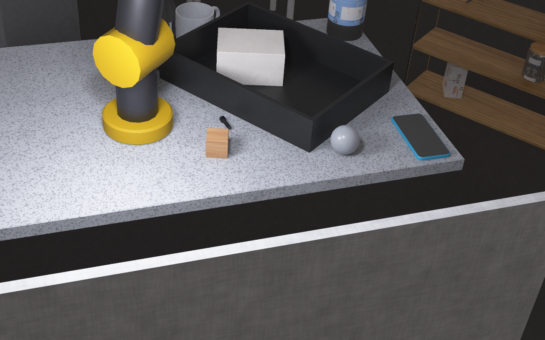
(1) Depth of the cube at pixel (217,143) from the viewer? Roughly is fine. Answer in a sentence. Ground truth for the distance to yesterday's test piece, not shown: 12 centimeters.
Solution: The camera is 150 centimeters from the cube at pixel (217,143).
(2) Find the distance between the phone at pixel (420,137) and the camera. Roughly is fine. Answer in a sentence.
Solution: That's 160 centimeters.
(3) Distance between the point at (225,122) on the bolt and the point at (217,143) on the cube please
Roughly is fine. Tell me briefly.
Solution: Somewhere around 11 centimeters.
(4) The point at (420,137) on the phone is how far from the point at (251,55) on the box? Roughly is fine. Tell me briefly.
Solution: 39 centimeters or so.
